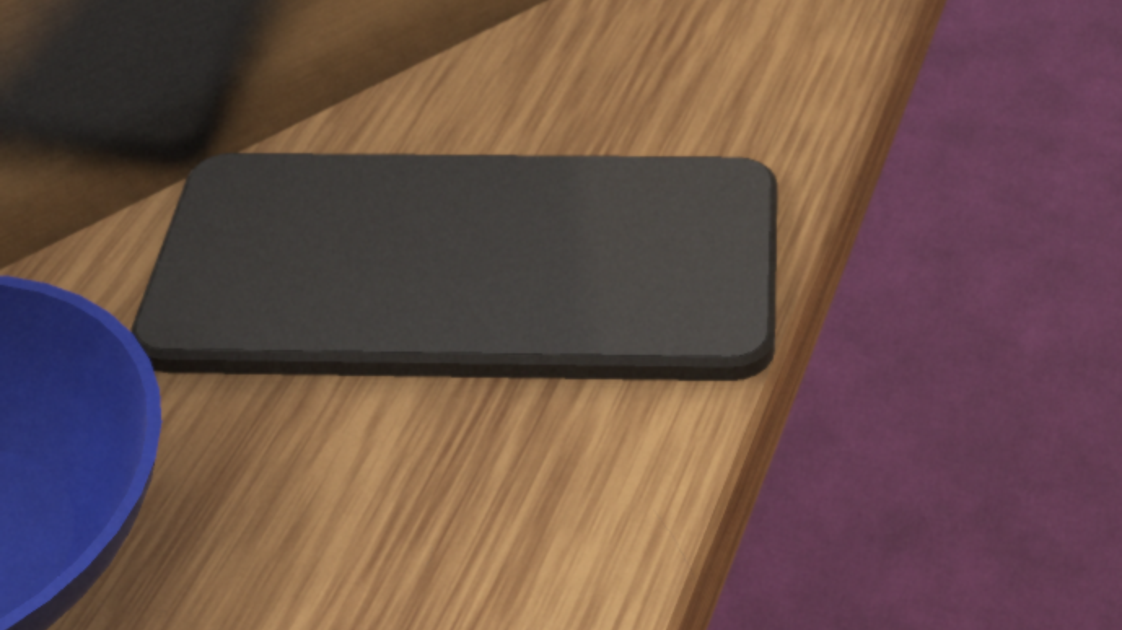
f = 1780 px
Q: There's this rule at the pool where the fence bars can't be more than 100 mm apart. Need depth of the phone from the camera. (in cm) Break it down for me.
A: True size ~ 15.8 cm
Edge pixels: (156, 263), (776, 269)
Size in pixels = sqrt((776 - 156)**2 + (269 - 263)**2) = 620 px
Depth = focal length * true size / size in pixels = 1780 * 15.8 / 620 = 45.4 cm
